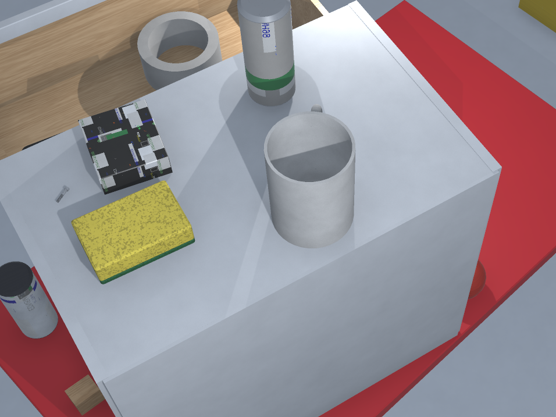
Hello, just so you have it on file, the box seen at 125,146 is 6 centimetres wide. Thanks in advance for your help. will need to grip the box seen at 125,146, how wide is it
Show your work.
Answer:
Real size ≈ 6.0 cm, as given
Answer: 6.0 cm
